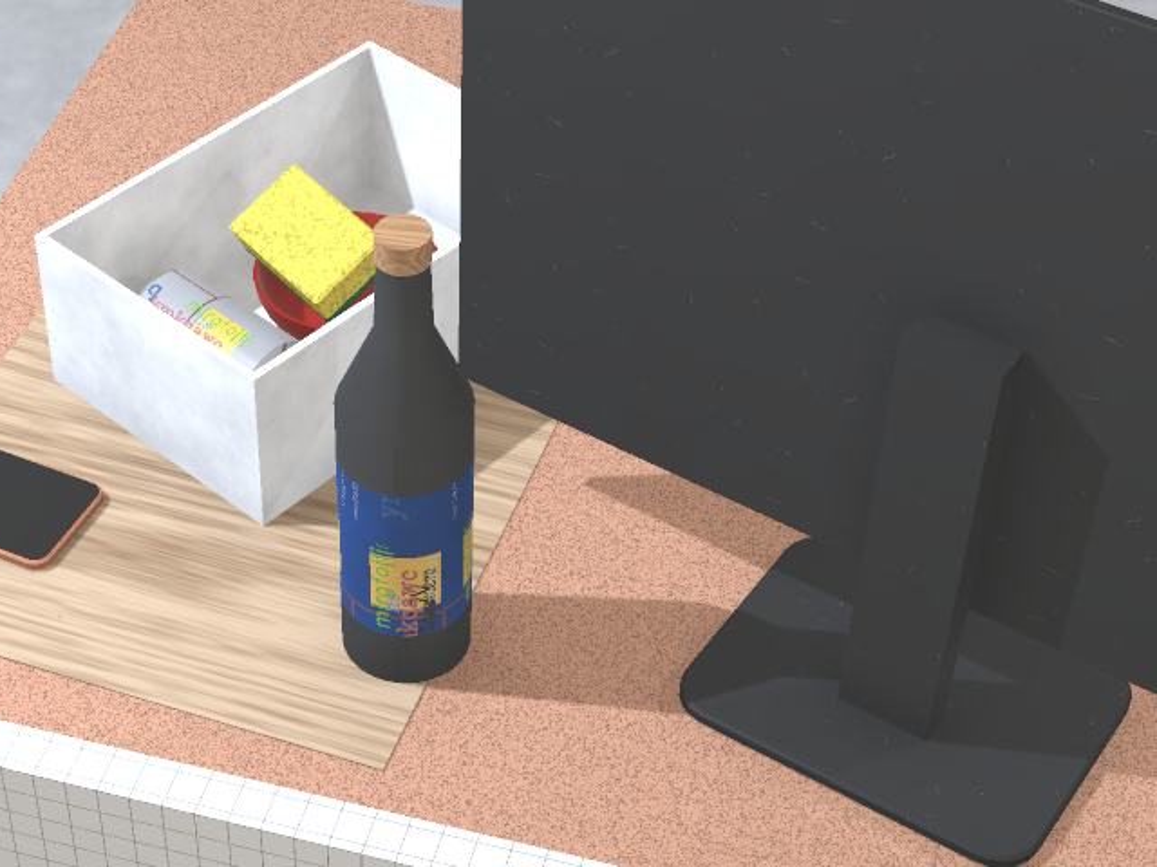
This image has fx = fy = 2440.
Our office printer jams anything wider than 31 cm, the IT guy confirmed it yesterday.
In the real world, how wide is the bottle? 7 cm
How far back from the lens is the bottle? 130 cm
